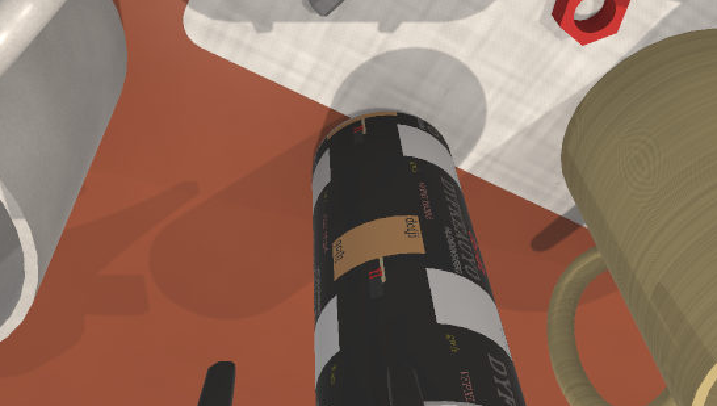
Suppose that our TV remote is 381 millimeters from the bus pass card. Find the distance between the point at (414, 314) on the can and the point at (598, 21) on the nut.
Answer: Approx. 125 millimeters.
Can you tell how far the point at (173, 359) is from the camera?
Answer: Approx. 332 millimeters.
